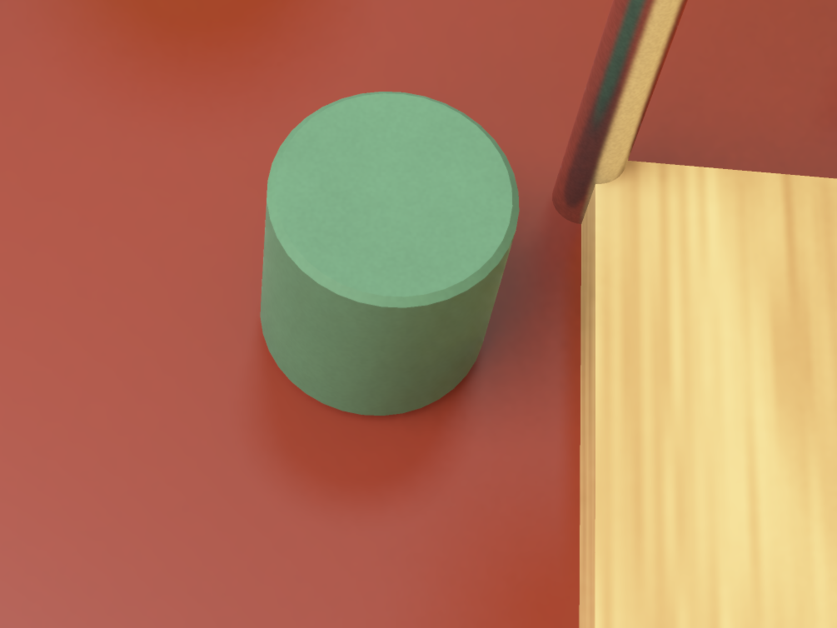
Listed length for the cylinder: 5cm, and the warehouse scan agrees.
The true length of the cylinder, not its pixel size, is 5cm.
